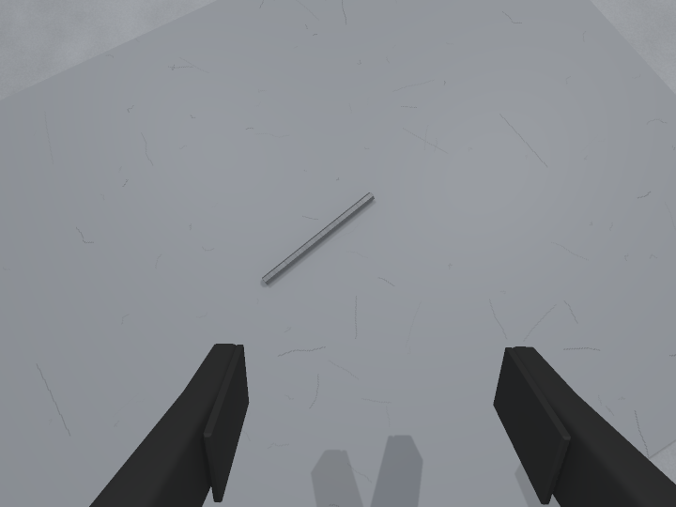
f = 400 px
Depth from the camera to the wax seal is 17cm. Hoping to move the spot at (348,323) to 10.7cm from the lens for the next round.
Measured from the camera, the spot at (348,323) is 15.4cm away.
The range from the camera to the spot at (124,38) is 19.2cm.
